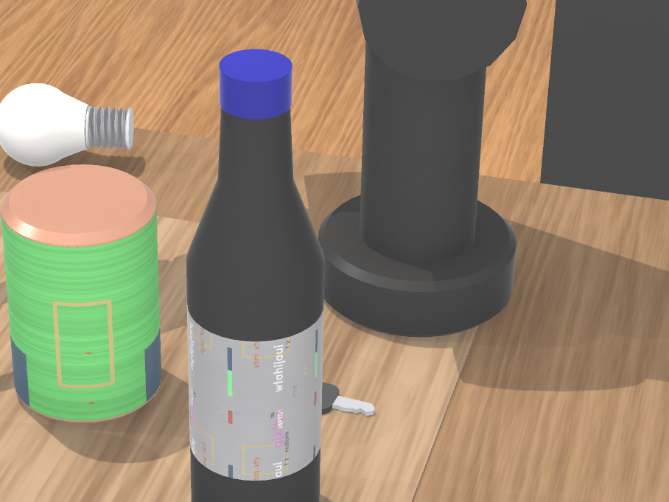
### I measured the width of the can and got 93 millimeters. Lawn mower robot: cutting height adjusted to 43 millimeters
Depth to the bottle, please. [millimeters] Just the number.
1125

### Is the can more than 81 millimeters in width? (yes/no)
Yes.

